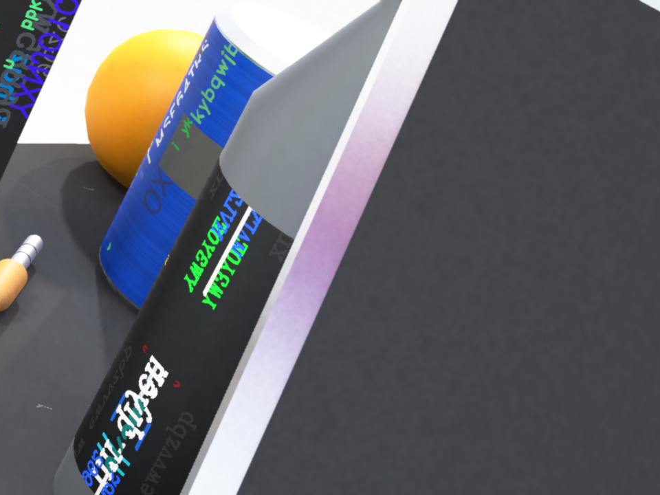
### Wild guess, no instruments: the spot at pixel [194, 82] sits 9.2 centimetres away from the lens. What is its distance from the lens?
48 centimetres.

